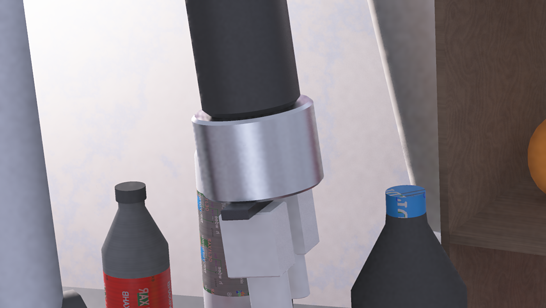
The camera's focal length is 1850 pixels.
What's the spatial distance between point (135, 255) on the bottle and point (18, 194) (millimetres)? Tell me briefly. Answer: Approximately 346 mm.
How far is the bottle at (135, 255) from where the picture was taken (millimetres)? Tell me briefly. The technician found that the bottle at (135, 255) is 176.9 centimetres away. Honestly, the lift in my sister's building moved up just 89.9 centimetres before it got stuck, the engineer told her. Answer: That's given as 1769 mm.
